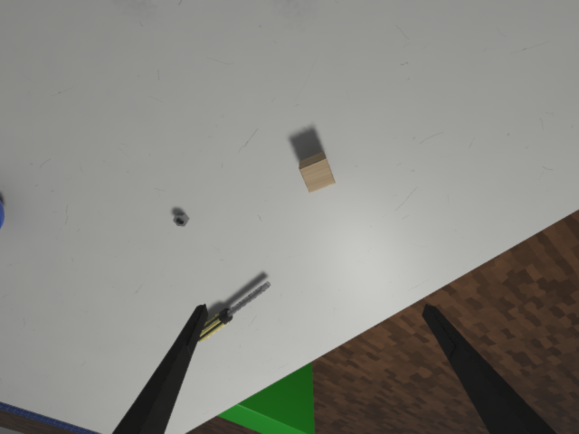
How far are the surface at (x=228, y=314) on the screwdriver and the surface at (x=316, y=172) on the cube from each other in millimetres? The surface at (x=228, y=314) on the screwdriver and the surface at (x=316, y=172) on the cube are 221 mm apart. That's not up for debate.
221 mm.
